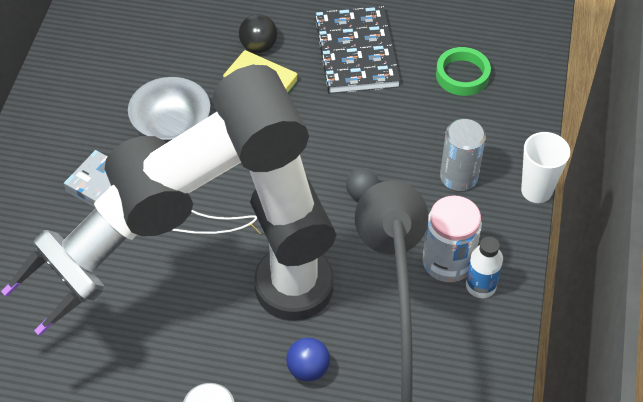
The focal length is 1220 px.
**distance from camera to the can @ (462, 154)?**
2 meters.

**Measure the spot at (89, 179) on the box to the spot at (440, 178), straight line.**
0.6 meters.

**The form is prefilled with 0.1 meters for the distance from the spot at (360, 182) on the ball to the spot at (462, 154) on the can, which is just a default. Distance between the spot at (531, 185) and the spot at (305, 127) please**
0.6 meters.

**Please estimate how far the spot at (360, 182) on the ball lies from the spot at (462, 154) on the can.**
0.18 meters.

